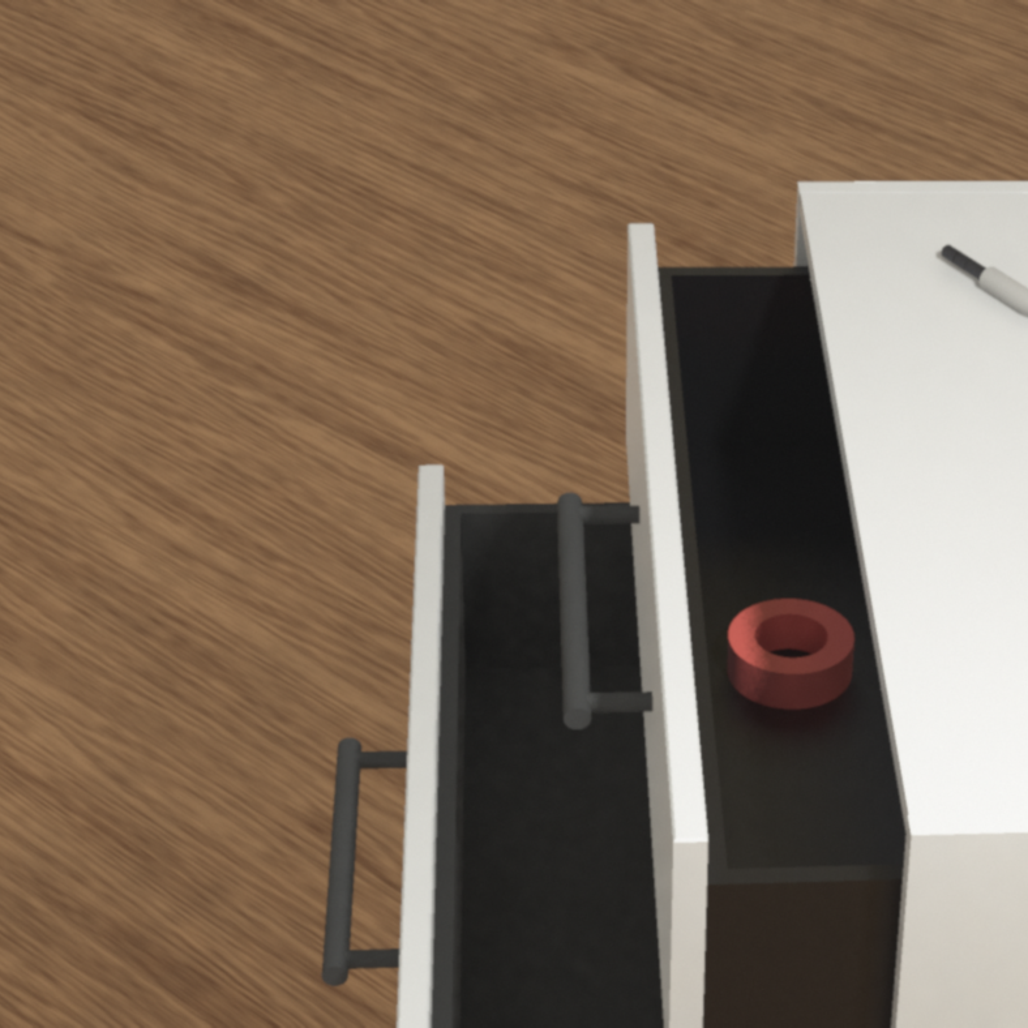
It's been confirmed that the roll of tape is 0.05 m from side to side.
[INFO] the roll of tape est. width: 0.05 m
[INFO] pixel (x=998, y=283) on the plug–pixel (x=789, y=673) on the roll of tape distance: 0.19 m
